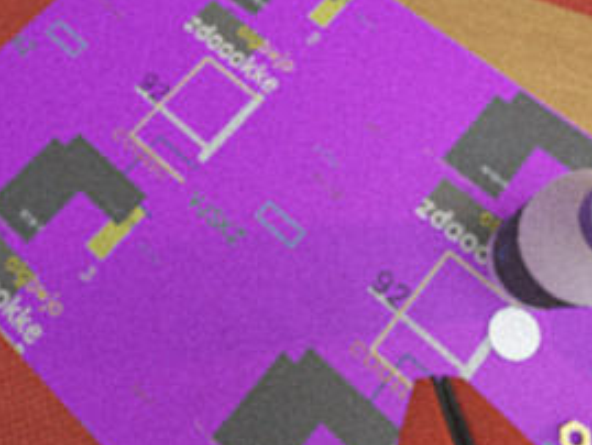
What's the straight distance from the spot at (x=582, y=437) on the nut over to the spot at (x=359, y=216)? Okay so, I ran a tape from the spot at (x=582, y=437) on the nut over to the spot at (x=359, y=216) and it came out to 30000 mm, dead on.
Roughly 156 mm. The 30000 mm figure must have the wrong number or unit.
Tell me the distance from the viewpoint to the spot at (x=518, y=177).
290 mm.
